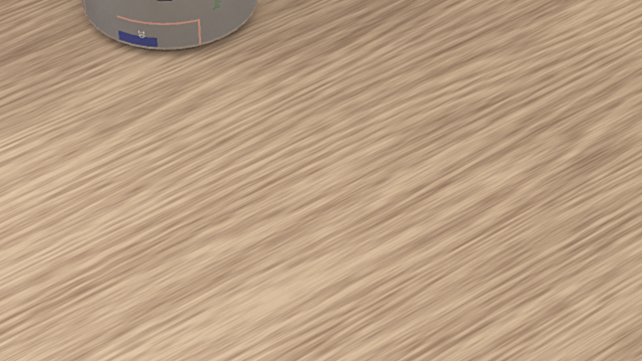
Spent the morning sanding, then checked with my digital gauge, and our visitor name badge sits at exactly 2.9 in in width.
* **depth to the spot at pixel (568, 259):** 22.6 in
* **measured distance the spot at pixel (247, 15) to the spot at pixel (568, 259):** 7 in
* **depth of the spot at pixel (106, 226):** 22.9 in
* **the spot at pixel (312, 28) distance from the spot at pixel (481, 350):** 7.3 in
